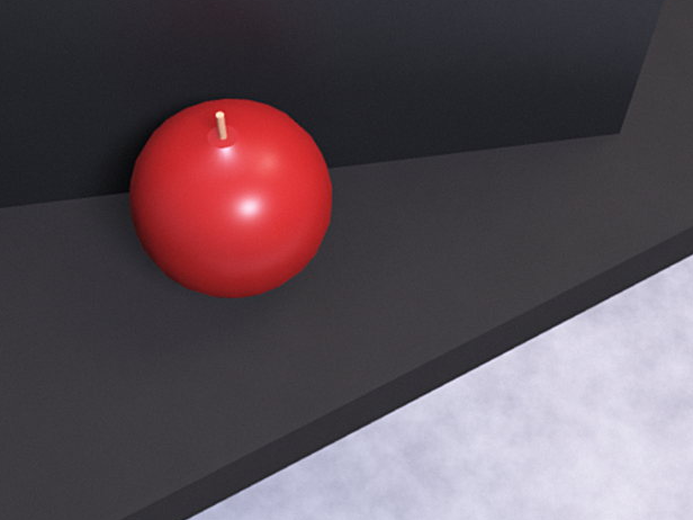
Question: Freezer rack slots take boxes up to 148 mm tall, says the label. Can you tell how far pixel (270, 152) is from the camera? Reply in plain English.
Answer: Its depth is about 317 mm.

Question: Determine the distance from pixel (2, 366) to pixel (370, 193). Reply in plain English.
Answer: Approximately 149 mm.

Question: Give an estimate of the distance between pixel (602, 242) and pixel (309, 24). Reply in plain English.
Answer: It's about 137 mm.

